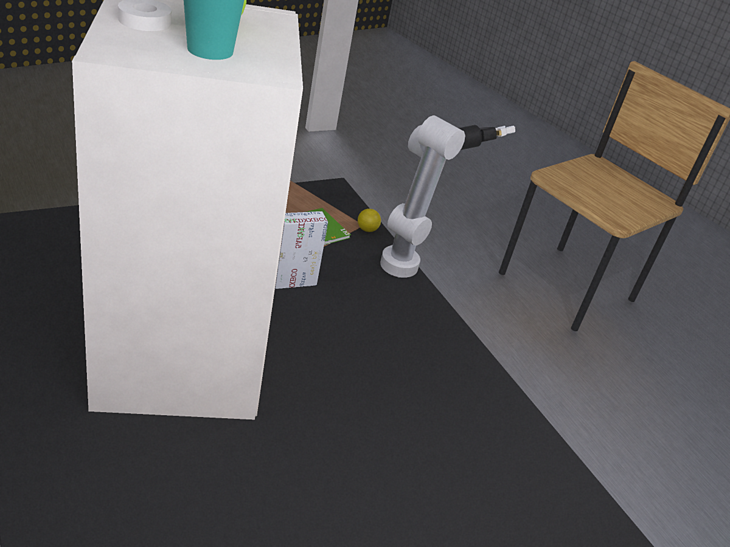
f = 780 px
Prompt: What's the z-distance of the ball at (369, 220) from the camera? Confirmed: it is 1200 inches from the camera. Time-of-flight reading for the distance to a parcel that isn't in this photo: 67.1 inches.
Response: About 73 inches, going by the photo. Is 1200 inches a typo?

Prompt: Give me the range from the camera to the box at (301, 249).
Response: 63.5 inches

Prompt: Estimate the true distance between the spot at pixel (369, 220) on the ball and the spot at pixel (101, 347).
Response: 31.4 inches

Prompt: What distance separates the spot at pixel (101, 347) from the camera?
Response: 48.2 inches

